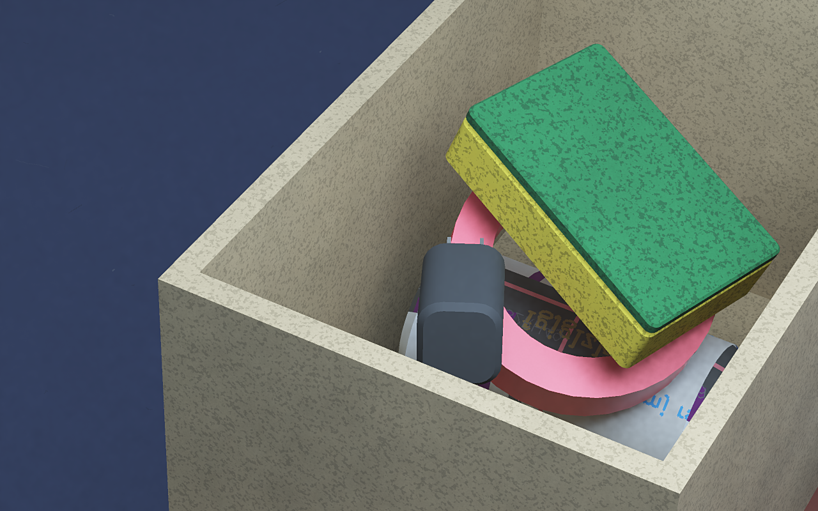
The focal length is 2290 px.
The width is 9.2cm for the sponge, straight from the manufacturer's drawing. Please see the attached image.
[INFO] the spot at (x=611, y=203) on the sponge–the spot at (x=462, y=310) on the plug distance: 9.1cm.
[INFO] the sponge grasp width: 9.2cm.
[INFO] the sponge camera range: 101cm.
